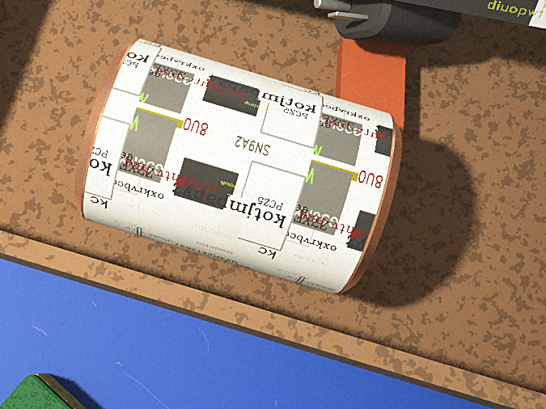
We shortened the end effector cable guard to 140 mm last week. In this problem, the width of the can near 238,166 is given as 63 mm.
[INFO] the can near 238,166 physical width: 63 mm
